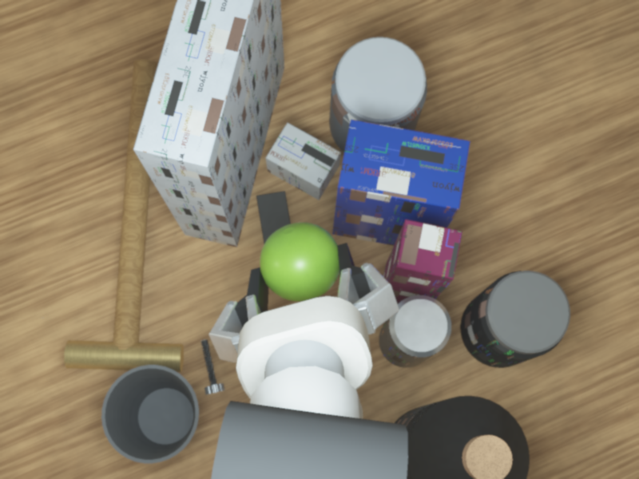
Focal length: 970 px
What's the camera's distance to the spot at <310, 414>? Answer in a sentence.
The spot at <310, 414> sits about 20.5 inches away.

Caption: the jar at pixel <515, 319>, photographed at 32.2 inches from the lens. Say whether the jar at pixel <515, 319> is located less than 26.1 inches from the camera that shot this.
No.

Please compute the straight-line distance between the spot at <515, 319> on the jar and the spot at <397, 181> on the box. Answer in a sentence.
I get 6.1 inches.

